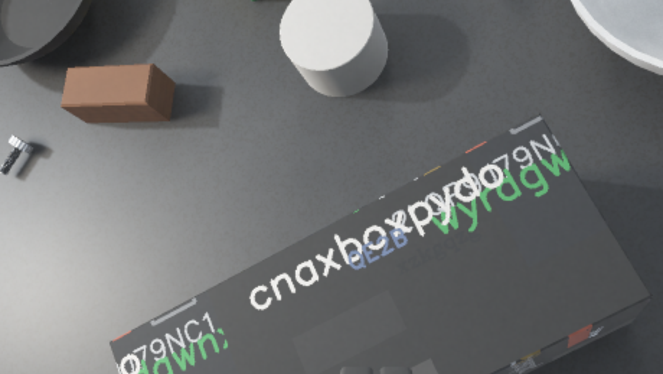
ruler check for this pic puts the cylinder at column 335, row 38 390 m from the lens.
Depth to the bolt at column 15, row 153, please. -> Depth: 459 millimetres.
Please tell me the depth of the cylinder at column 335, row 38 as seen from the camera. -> About 388 millimetres, going by the photo. Is 390 m a typo?
